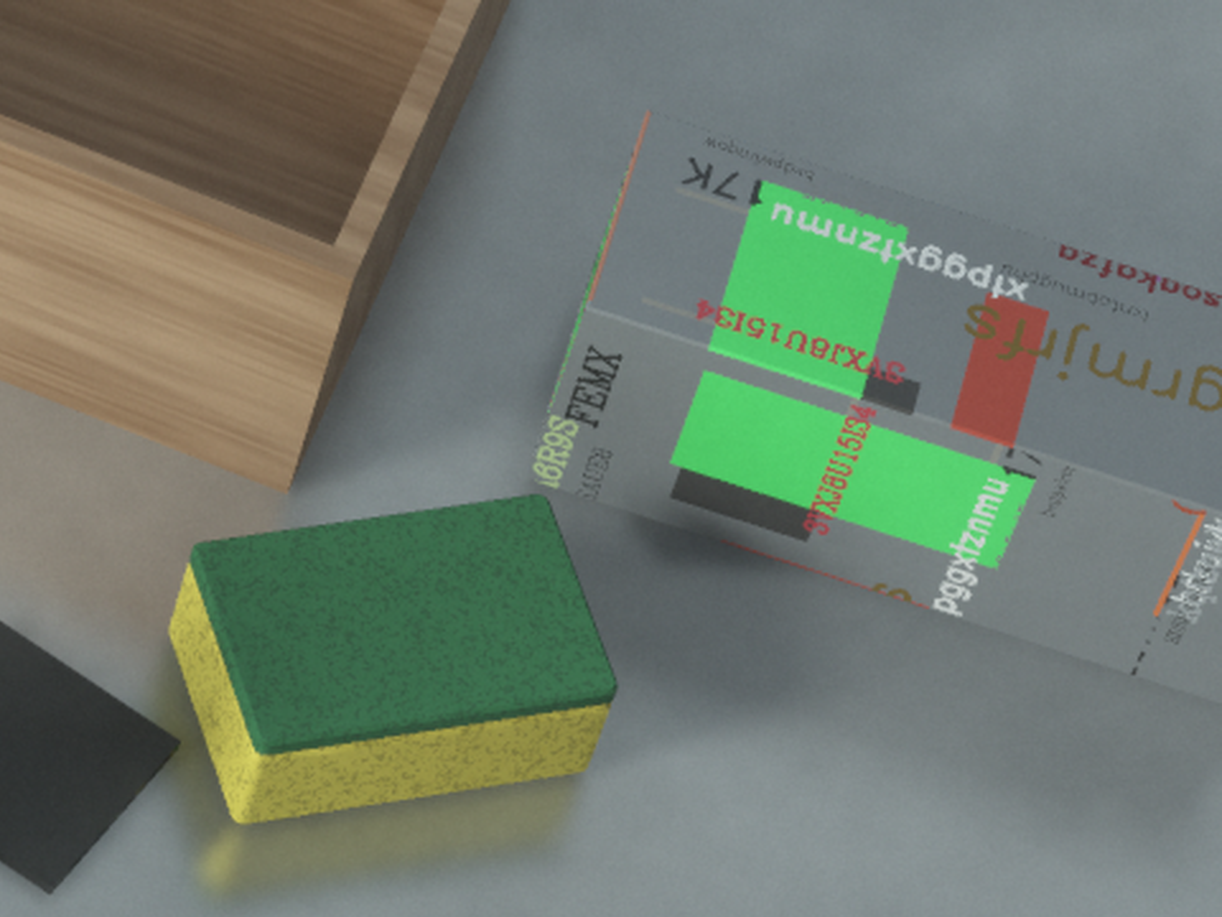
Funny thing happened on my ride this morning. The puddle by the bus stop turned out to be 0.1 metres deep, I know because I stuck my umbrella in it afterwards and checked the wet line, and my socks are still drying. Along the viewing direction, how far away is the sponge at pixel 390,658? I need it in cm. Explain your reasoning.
Real span ≈ 9.6 cm
Edges: (190, 688), (593, 626)
Span in the image = sqrt((593 - 190)^2 + (688 - 626)^2) = 408 px
Focal length ≈ 8070 px
Depth = focal length * real span / span in the image = 8070 * 9.6 / 408 = 189.9 cm
